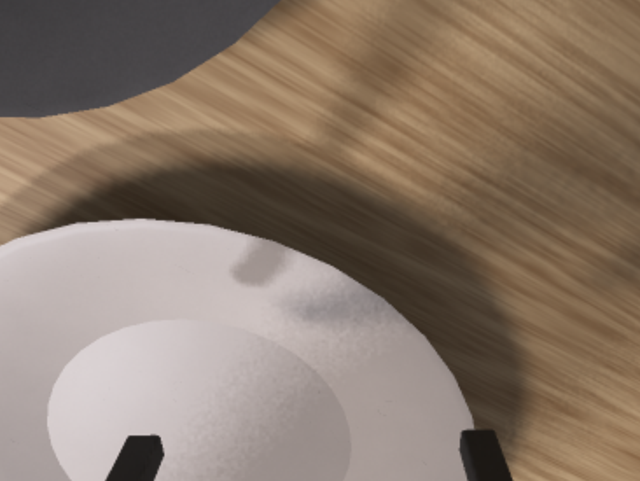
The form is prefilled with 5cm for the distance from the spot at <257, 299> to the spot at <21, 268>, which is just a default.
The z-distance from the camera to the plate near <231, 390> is 17.9cm.
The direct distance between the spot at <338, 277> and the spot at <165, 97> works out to 6.7cm.
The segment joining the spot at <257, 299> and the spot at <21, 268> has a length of 6.4cm.
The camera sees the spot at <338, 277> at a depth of 13.8cm.
